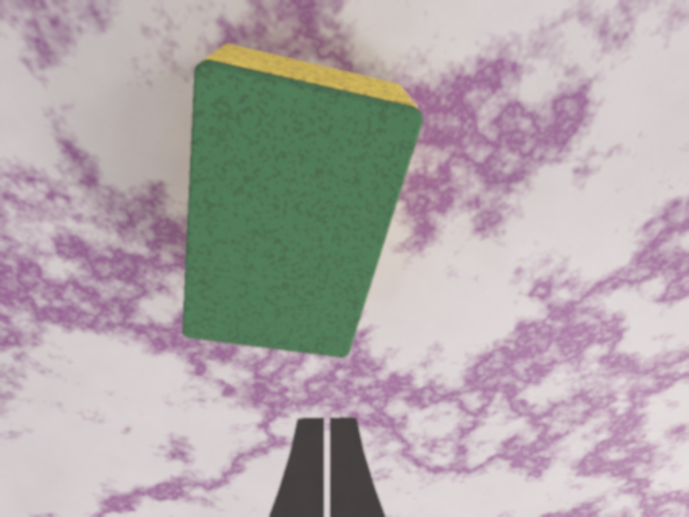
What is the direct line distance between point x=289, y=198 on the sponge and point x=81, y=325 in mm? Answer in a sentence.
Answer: I'd say 140 mm.
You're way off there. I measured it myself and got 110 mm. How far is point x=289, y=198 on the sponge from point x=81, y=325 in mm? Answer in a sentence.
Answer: No need to estimate: it's 110 mm.
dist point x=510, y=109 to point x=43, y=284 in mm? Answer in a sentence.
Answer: It comes to 166 mm.
